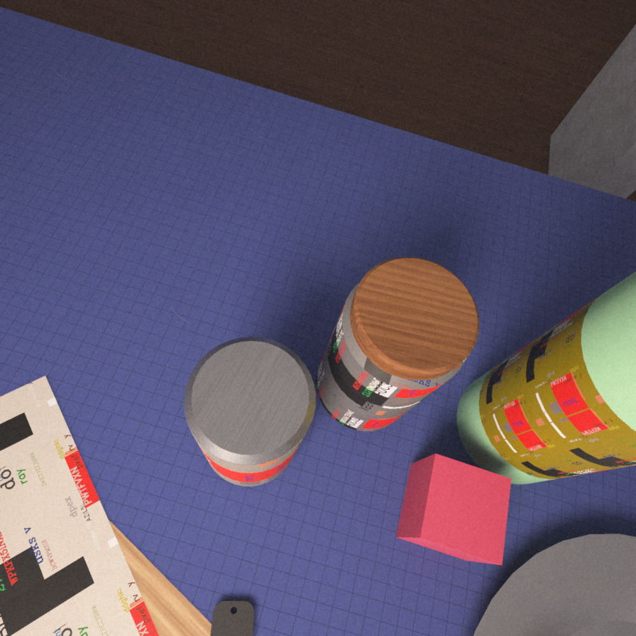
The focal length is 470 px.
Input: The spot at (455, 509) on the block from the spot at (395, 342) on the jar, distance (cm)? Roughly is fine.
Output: 13 centimeters
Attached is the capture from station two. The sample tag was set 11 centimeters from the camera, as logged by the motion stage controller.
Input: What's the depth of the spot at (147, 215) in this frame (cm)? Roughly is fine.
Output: 41 centimeters
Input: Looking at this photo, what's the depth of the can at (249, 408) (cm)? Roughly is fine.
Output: 23 centimeters
